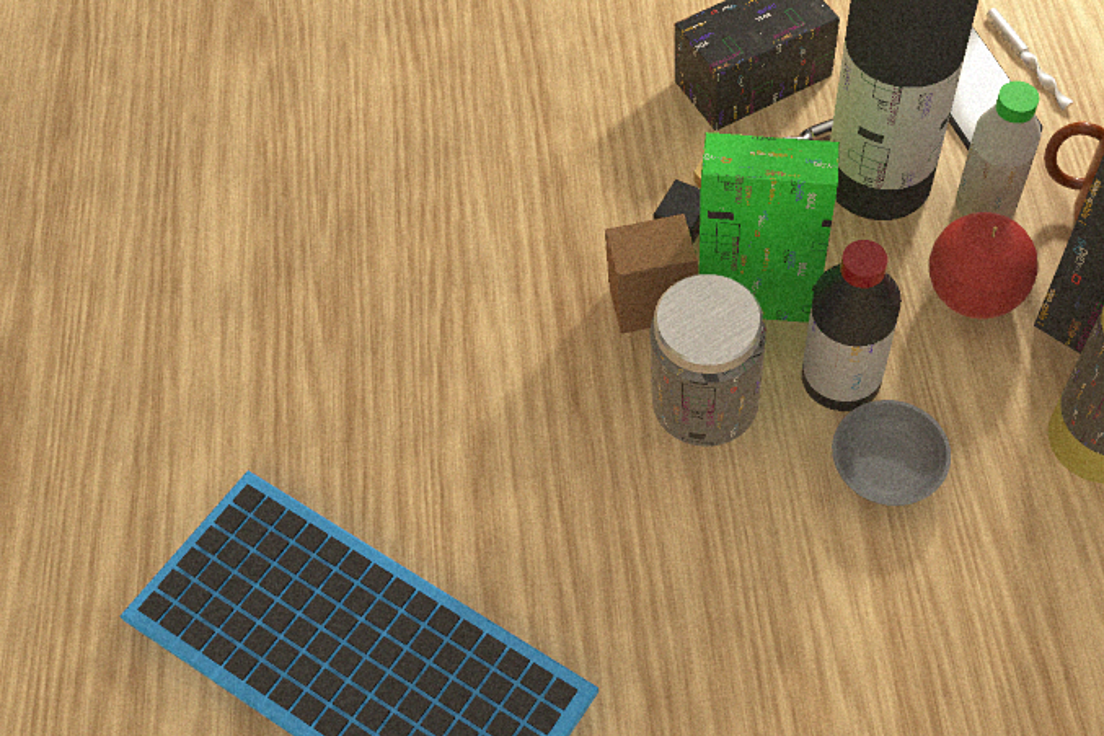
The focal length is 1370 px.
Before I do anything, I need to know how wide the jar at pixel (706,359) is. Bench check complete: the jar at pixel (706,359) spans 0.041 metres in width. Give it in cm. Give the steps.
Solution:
Physical size ≈ 4.1 cm (from the question)
There's nothing to calculate: the width is 4.1 cm.
